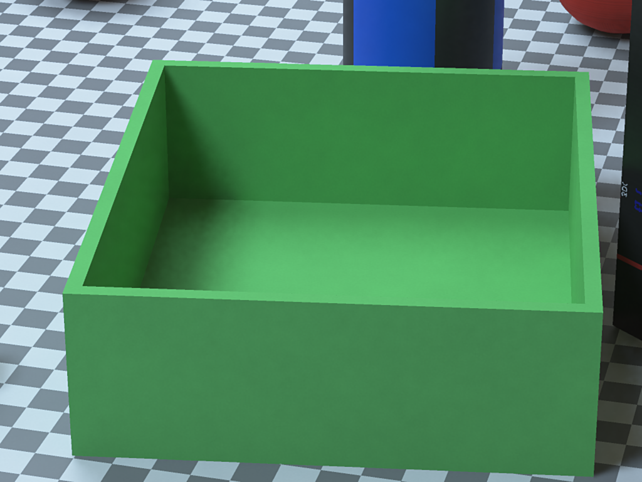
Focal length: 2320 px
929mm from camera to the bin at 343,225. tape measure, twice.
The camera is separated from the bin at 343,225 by 929mm.
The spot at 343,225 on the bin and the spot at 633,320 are 137mm apart.
